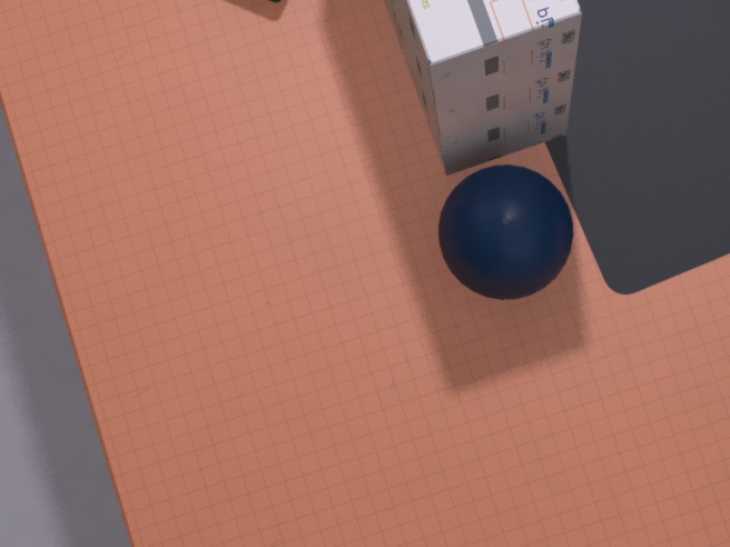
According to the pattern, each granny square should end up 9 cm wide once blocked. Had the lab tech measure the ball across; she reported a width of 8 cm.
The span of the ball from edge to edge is 8 cm.
